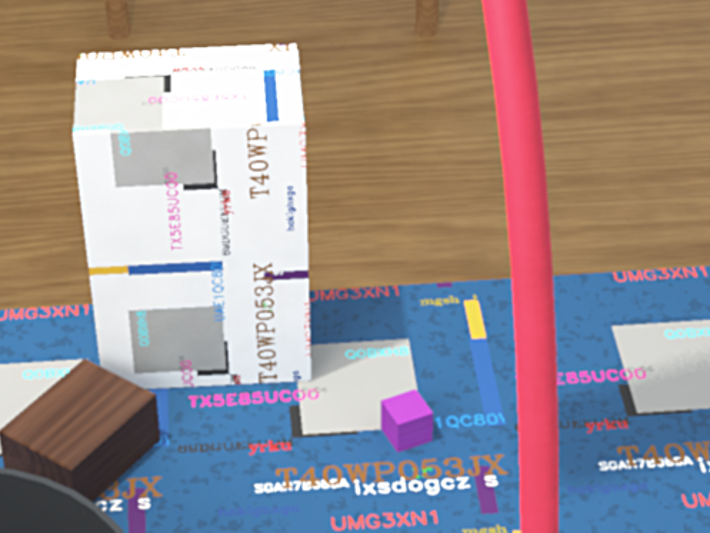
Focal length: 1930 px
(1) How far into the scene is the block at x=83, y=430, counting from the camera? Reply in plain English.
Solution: Measured from the camera, the block at x=83, y=430 is 909 mm away.
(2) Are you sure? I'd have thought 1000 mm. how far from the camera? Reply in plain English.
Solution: The z-distance from the camera to the block at x=83, y=430 is 909 mm.
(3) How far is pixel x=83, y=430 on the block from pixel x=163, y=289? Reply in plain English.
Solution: The direct distance between pixel x=83, y=430 on the block and pixel x=163, y=289 works out to 80 mm.
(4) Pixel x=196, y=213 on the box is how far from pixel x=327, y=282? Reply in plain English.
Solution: The 3D distance between pixel x=196, y=213 on the box and pixel x=327, y=282 comes to 1106 mm.
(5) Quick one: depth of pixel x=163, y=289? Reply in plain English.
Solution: The camera is separated from pixel x=163, y=289 by 937 mm.
